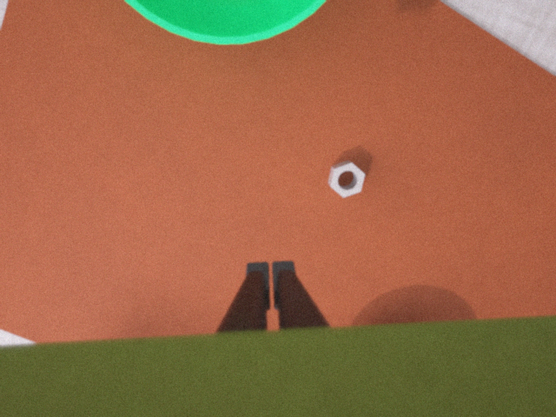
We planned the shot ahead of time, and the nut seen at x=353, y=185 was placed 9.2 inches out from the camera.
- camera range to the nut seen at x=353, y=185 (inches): 9.2
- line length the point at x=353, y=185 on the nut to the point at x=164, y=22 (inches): 5.7
